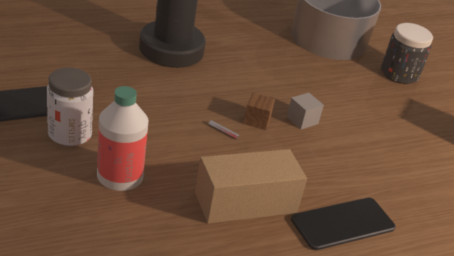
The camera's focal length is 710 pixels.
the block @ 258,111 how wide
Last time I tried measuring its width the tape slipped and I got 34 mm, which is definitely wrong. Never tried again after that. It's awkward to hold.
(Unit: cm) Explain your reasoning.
Depth ≈ 120.4 cm
Endpoints: (246, 108), (271, 114)
Size in pixels = √((271 − 246)² + (114 − 108)²) = 26 px
Real size = depth × size in pixels ÷ focal length = 120.4 × 26 ÷ 710 = 4.4 cm
